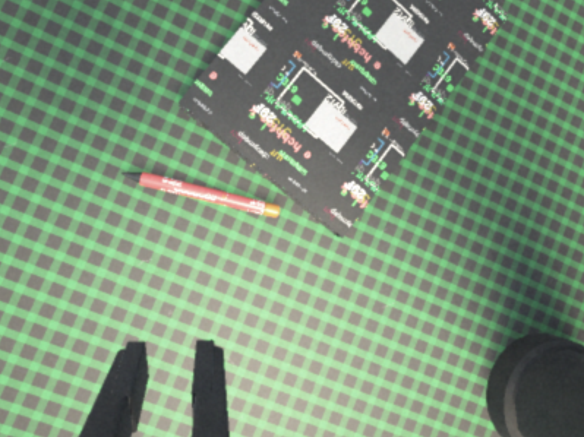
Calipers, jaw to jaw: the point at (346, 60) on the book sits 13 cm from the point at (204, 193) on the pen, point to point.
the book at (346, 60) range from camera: 28 cm
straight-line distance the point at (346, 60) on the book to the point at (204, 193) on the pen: 13 cm
